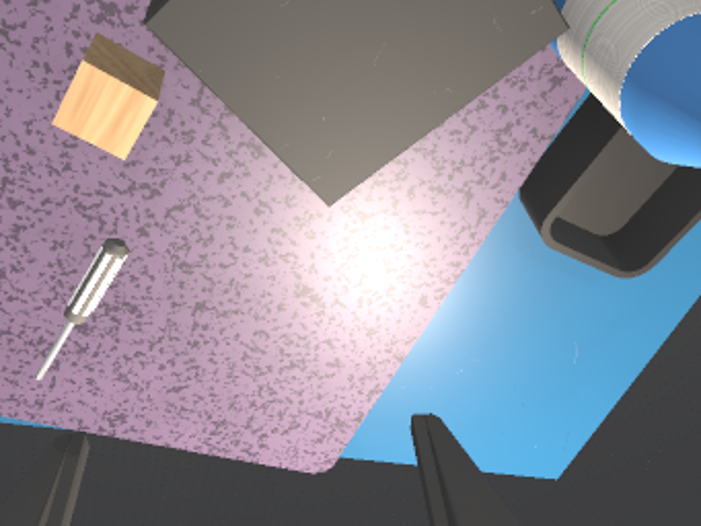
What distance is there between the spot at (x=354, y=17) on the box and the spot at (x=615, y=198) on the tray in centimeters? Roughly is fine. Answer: 19
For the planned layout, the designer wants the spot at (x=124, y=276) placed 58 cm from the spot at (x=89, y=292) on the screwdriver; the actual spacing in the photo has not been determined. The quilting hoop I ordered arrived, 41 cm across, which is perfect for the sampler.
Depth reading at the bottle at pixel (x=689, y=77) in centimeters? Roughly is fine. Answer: 22
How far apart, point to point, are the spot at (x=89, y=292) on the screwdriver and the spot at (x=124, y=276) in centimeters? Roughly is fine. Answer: 2
